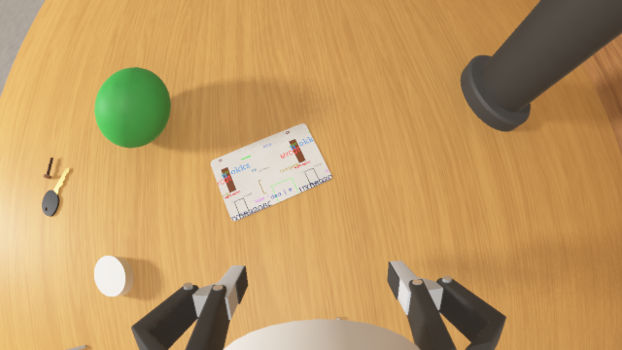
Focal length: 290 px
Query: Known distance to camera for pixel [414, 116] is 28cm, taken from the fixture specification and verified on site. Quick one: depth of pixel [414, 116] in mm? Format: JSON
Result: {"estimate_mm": 280}
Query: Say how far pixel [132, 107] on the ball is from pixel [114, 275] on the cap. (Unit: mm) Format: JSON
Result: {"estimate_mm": 145}
